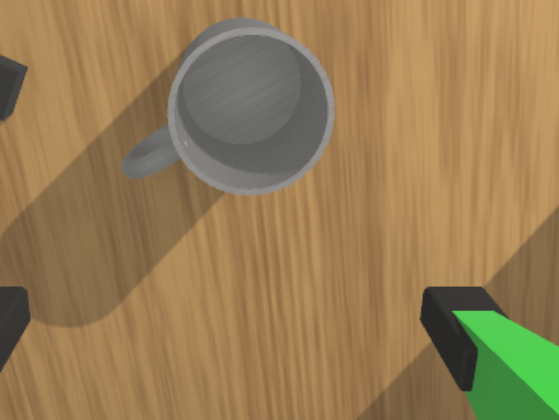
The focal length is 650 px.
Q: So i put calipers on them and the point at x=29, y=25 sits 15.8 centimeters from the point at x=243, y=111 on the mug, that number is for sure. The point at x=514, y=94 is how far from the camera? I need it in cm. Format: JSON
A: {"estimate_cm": 49.3}
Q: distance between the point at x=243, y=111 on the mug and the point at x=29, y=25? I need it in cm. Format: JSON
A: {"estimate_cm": 15.8}
